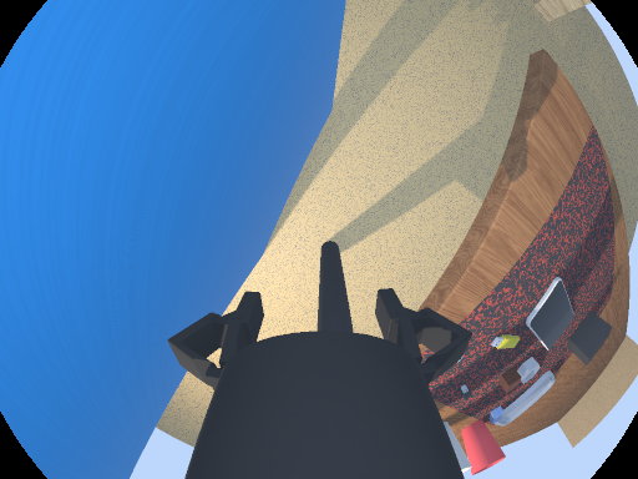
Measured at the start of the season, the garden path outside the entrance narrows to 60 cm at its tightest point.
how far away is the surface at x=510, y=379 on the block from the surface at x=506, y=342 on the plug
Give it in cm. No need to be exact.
10 cm.
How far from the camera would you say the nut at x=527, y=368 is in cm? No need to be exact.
20 cm.
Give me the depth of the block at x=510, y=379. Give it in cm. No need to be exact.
20 cm.
